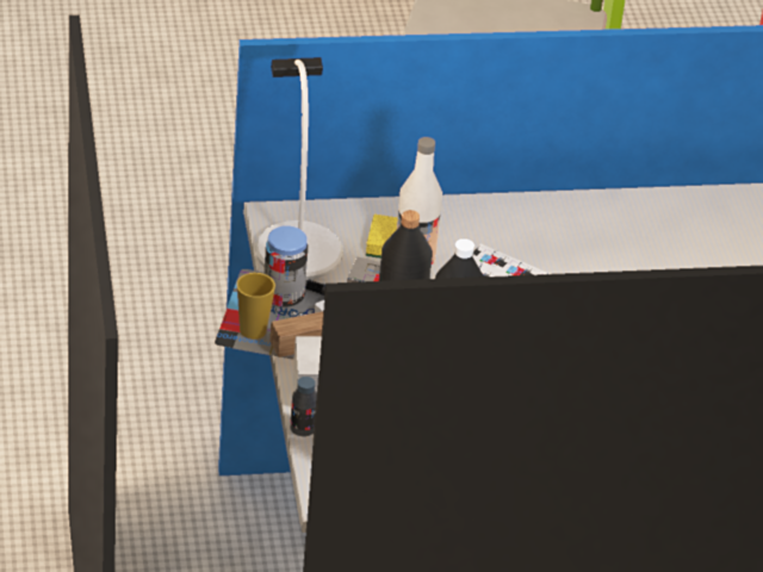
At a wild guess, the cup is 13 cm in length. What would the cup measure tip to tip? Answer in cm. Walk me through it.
Depth ≈ 485.4 cm
Edges: (255, 273), (255, 339)
Apparent size = 339 − 273 = 66 px
Focal length ≈ 2760 px
Actual size = depth × apparent size ÷ focal length = 485.4 × 66 ÷ 2760 = 11.6 cm
